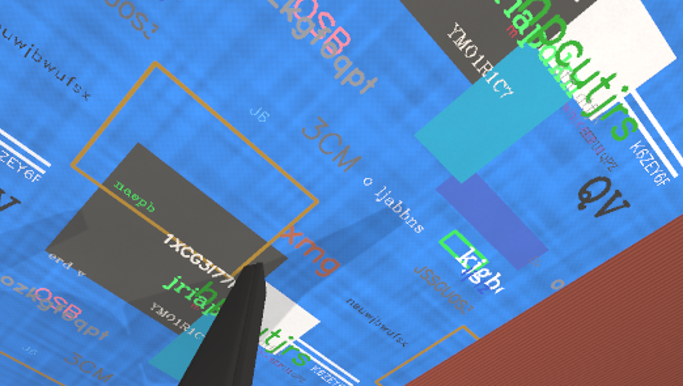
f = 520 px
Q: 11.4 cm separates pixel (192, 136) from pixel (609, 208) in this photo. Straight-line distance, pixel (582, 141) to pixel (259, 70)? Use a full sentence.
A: Between pixel (582, 141) and pixel (259, 70), the distance is 8.3 cm.
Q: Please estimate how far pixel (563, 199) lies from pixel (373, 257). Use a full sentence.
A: As the crow flies, pixel (563, 199) to pixel (373, 257) is 5.5 cm.
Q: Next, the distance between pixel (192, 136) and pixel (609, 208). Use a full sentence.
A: Measured point to point, pixel (192, 136) and pixel (609, 208) are 11.4 cm apart.
